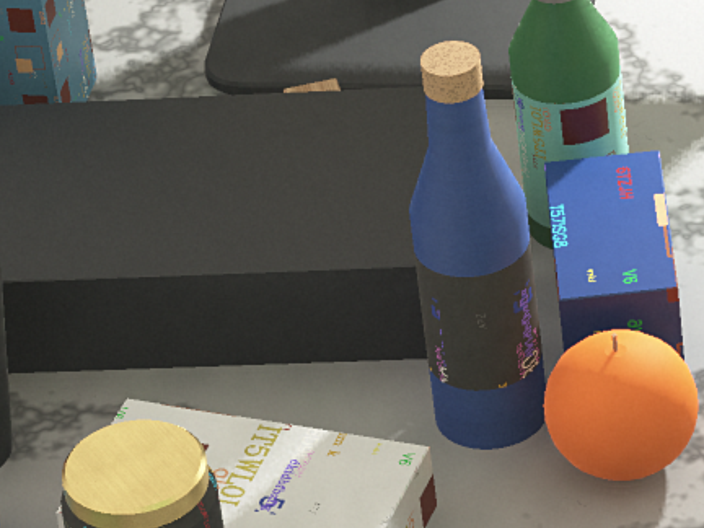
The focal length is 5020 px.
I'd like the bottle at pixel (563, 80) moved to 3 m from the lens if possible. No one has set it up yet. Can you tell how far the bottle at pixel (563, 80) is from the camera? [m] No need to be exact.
2.7 m.
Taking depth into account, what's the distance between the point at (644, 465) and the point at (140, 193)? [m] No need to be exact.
0.3 m.
